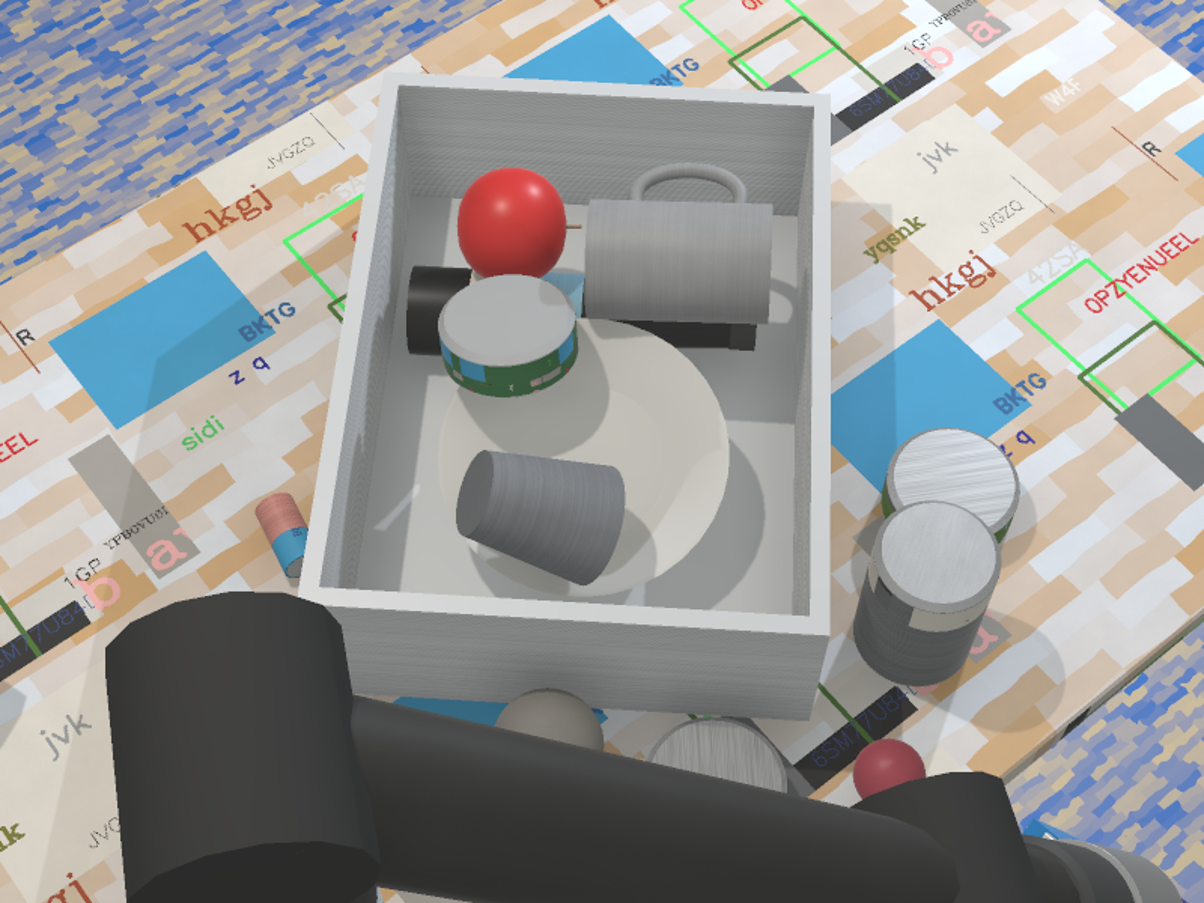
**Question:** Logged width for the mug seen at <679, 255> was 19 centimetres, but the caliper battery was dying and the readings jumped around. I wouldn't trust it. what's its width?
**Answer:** 11.4 centimetres

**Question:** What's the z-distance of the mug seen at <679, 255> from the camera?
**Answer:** 116.7 centimetres

